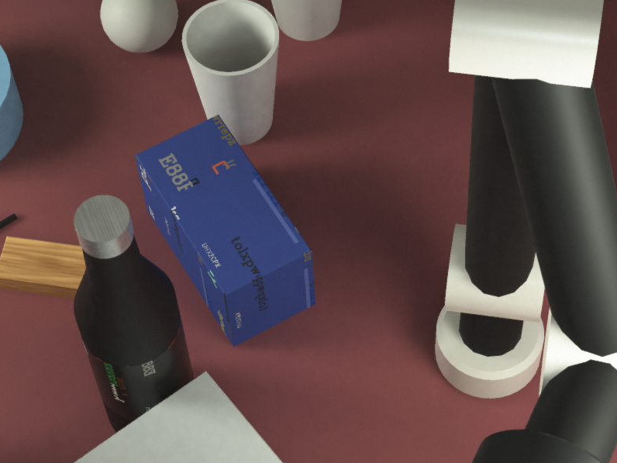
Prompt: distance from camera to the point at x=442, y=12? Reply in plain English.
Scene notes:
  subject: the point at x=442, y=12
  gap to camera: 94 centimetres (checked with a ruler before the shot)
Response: The z-distance from the camera to the point at x=442, y=12 is 94 centimetres.

